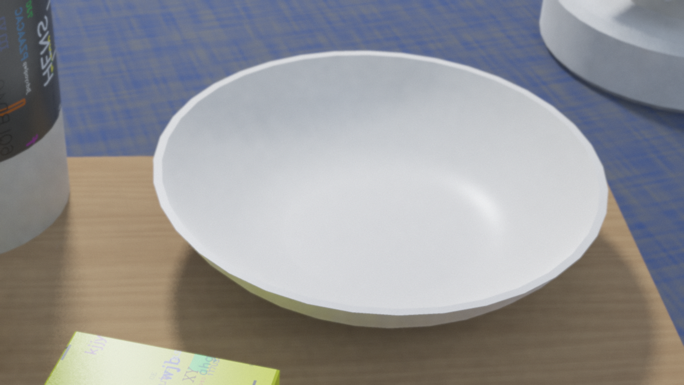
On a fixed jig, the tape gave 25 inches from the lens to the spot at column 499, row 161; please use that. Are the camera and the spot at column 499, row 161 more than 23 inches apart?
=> yes
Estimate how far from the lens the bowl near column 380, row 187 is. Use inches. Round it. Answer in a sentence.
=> The camera is separated from the bowl near column 380, row 187 by 25 inches.
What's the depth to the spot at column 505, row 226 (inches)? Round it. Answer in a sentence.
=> The depth at the spot at column 505, row 226 is 24 inches.
